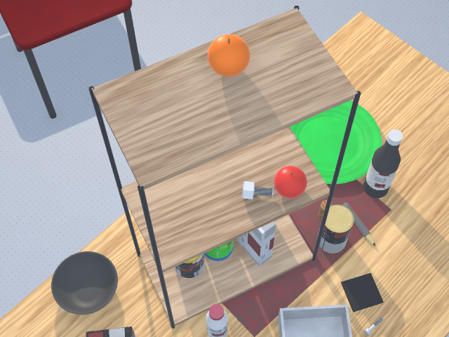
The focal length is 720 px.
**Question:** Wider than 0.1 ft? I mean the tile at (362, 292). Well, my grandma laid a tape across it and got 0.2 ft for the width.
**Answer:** yes

